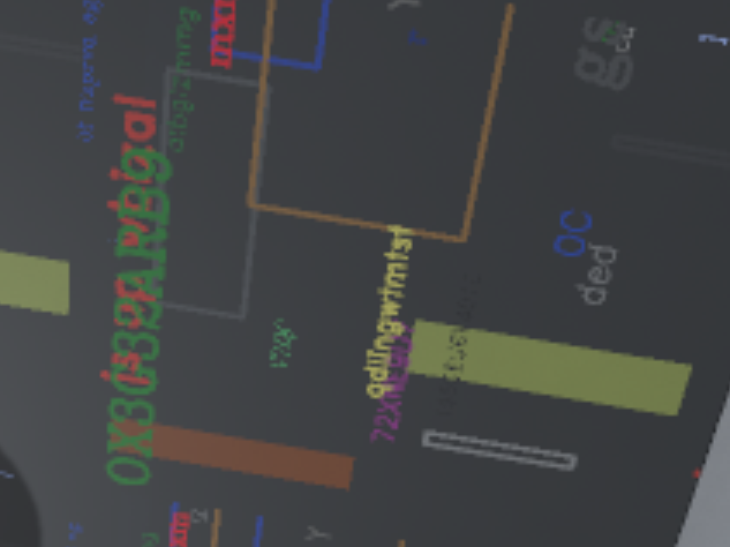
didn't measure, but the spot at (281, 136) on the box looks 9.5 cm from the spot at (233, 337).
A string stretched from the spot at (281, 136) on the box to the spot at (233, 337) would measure 4.6 cm.
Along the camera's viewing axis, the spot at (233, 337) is 26.5 cm out.
